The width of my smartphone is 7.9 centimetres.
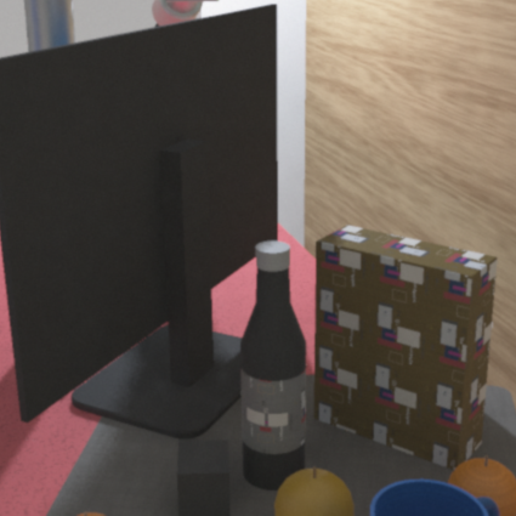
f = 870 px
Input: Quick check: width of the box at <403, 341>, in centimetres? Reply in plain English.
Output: 17.1 centimetres wide.
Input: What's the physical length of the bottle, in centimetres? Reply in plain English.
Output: Approximately 23.6 centimetres.
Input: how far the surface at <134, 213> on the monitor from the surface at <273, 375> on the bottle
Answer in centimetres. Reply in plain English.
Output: I'd say 22.3 centimetres.
